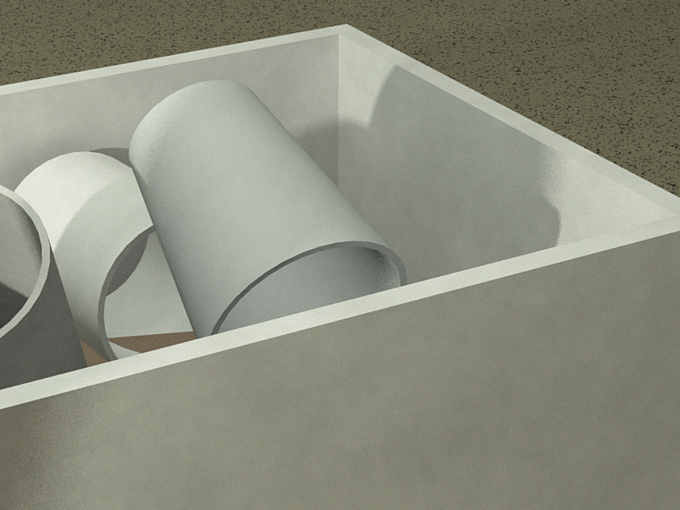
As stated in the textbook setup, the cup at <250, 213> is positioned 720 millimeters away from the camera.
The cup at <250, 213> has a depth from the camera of 720 millimeters.
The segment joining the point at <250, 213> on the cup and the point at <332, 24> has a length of 979 millimeters.
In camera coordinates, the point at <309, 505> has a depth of 694 millimeters.
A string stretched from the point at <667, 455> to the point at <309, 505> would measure 174 millimeters.
